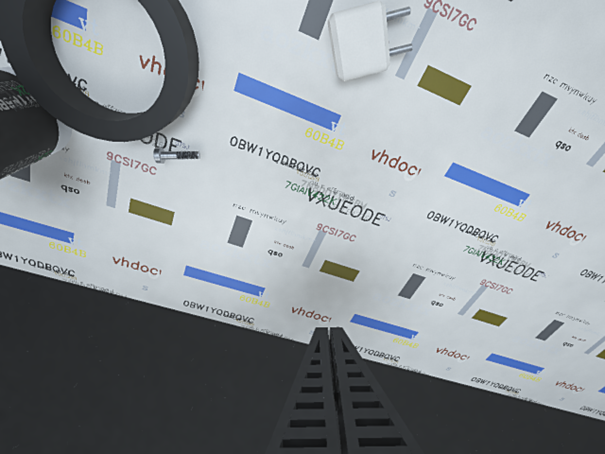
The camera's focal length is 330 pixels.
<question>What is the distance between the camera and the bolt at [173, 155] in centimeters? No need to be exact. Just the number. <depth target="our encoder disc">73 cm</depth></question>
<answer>23</answer>
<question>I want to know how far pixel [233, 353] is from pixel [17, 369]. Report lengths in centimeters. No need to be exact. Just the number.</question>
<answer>26</answer>
